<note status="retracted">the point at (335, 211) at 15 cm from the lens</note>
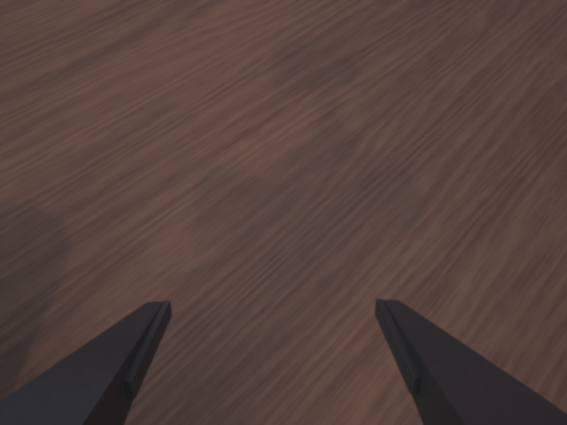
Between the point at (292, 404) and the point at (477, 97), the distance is 27 cm.
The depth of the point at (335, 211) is 24 cm.
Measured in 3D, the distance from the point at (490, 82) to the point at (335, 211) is 19 cm.
